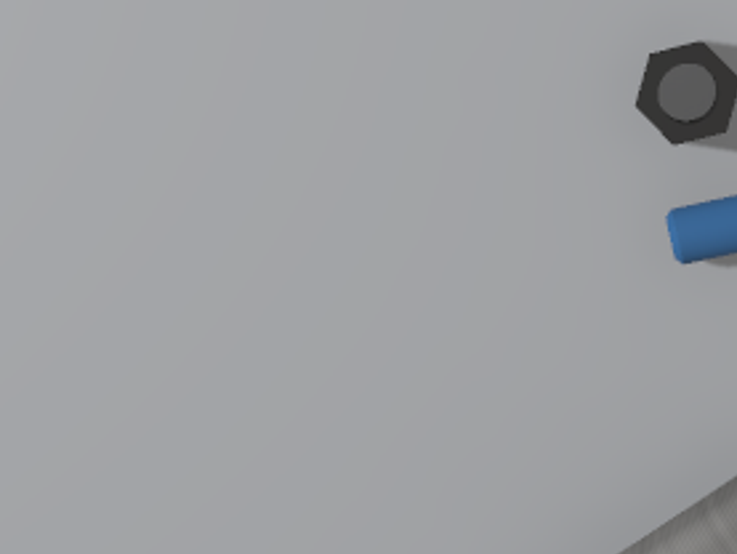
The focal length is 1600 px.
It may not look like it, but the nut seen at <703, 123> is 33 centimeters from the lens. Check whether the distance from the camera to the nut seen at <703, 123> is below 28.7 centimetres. nope
